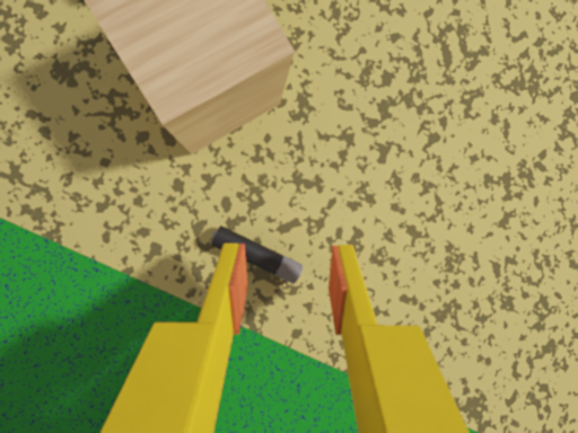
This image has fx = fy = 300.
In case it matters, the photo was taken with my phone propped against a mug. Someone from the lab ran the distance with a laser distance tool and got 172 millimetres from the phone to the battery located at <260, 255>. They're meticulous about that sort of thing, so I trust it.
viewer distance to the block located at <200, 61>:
120 millimetres
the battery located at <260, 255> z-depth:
172 millimetres
